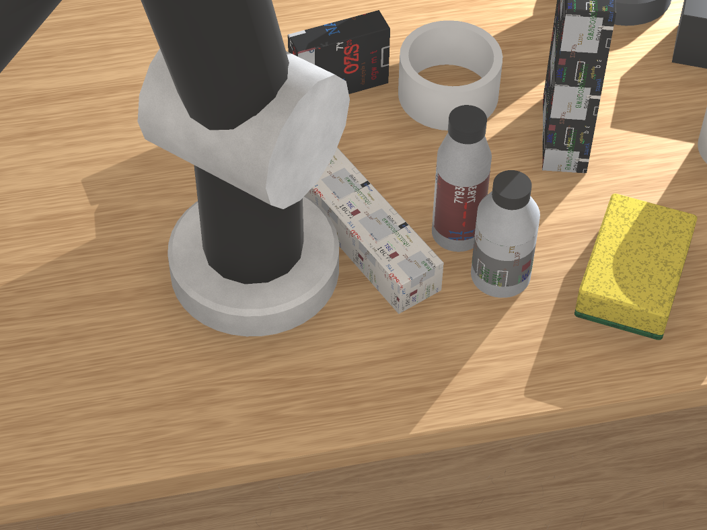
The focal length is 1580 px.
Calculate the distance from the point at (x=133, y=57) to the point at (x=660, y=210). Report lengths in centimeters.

roughly 50.6 centimetres

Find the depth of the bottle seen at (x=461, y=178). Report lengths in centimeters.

roughly 125.6 centimetres

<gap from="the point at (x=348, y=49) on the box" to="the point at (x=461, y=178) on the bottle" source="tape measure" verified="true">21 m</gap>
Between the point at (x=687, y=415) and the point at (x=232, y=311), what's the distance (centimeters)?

roughly 94.5 centimetres

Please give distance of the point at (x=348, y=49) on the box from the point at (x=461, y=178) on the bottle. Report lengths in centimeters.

Roughly 20.6 centimetres. The 21 m figure must have the wrong number or unit.

